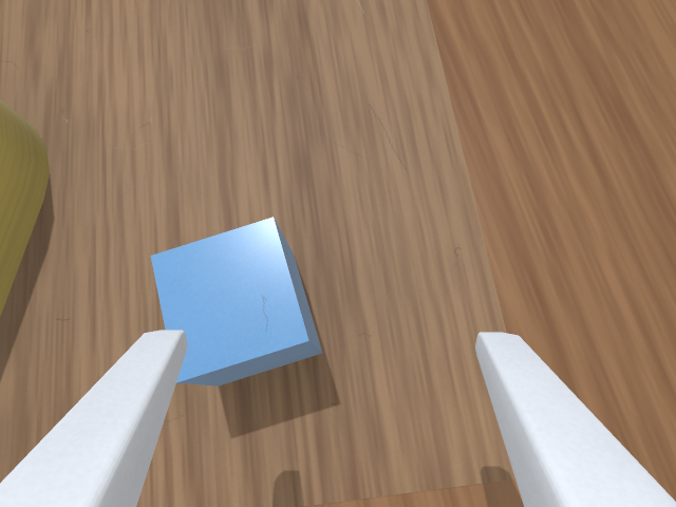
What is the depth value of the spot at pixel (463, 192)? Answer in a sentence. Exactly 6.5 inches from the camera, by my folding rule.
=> That's 6.5 inches.
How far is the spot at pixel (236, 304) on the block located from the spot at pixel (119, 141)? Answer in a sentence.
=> I get 3.8 inches.
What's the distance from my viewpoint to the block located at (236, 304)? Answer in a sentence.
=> The depth is 4.9 inches.
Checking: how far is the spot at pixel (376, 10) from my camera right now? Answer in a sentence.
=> It's 7.4 inches away.
